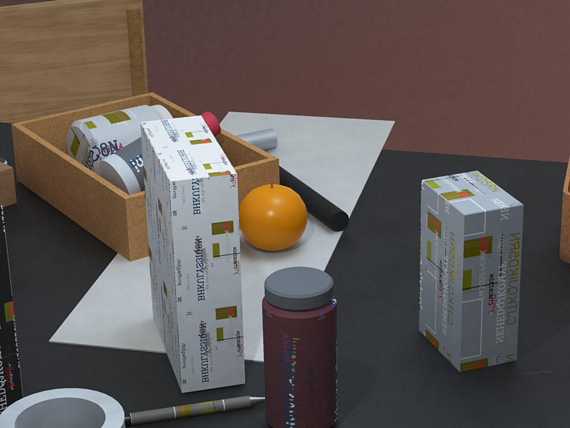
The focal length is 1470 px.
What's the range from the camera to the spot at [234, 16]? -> Approx. 19.3 feet.
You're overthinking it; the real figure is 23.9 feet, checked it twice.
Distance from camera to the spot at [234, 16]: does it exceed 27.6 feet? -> Nope.
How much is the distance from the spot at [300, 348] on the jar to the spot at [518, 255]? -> Approx. 1 foot.
